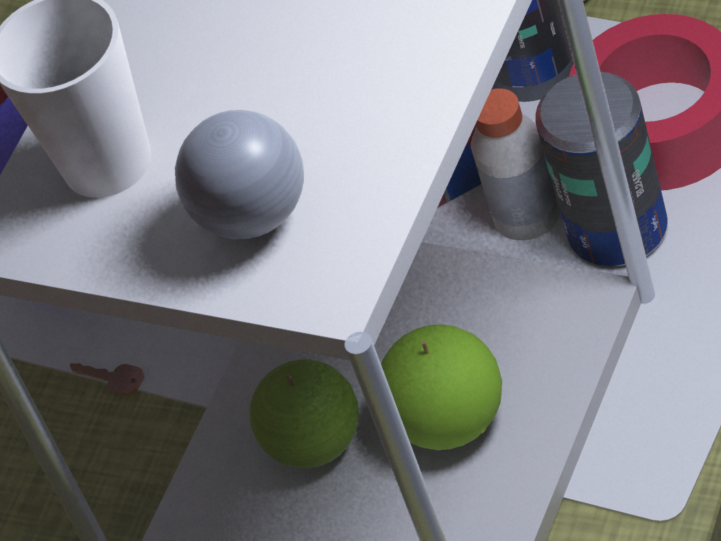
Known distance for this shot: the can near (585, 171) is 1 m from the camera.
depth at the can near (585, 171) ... 1 m
